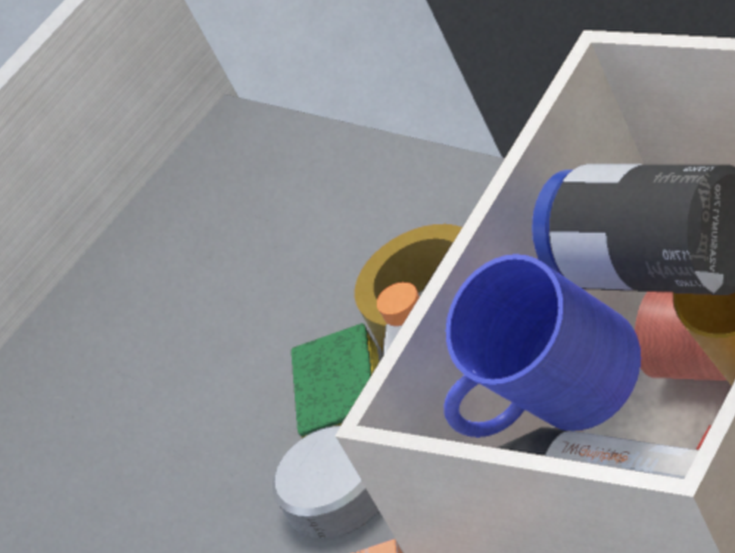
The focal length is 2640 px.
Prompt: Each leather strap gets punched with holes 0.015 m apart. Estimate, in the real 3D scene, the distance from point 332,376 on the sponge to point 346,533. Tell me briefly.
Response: approx 0.14 m

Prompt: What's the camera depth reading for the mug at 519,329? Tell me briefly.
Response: Around 1.72 m.

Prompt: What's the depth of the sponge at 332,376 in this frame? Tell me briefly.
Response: 2.02 m, roughly.

